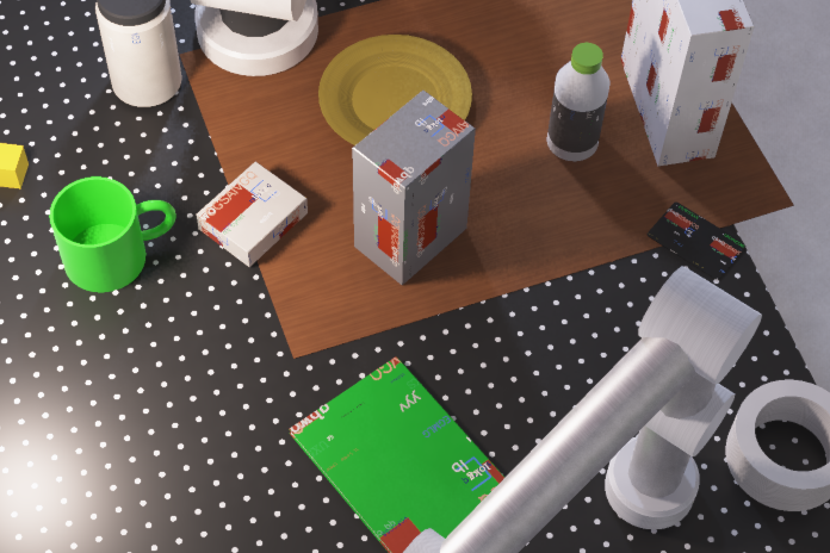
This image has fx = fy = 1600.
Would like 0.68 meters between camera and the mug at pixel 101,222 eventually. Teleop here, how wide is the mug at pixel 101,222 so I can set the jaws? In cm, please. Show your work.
Depth ≈ 156.1 cm
Opposite edges: (56, 198), (144, 259)
Size in pixels = sqrt((144 - 56)^2 + (259 - 198)^2) = 107 px
True size = depth * size in pixels / focal length = 156.1 * 107 / 1600 = 10.4 cm
